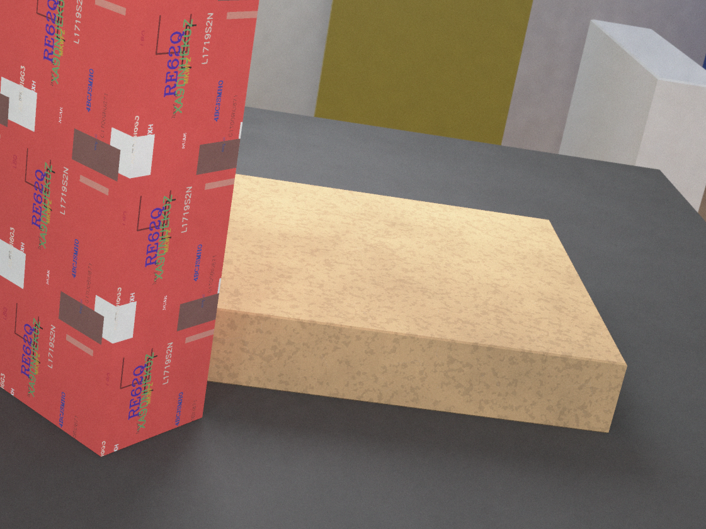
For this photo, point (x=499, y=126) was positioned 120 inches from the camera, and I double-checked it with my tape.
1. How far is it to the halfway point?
It works out to 60 inches.
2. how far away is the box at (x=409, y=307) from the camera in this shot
The depth is 25.9 inches.
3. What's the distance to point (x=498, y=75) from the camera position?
The camera is 118 inches from point (x=498, y=75).
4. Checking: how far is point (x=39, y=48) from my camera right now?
The depth is 20.5 inches.
